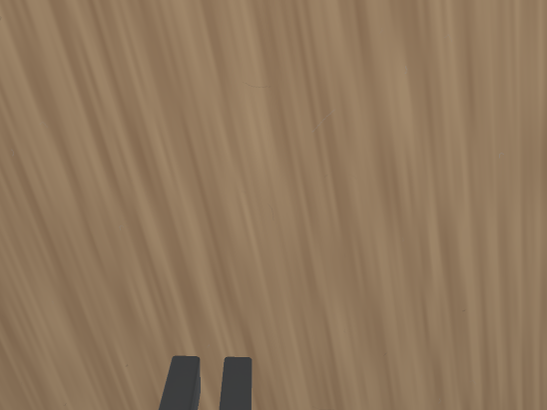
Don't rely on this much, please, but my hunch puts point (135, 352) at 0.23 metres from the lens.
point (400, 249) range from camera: 0.19 metres
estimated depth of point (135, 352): 0.21 metres
